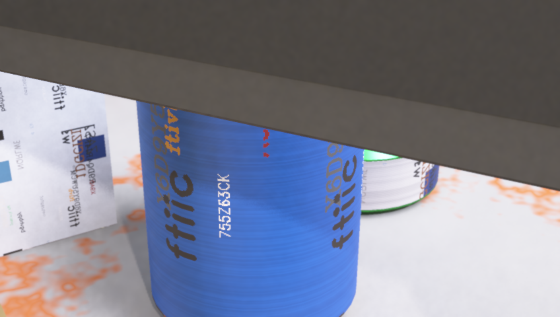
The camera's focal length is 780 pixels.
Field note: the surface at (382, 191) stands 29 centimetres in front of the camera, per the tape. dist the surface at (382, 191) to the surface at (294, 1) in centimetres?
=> 18.6
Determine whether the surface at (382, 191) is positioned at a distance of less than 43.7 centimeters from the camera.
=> yes
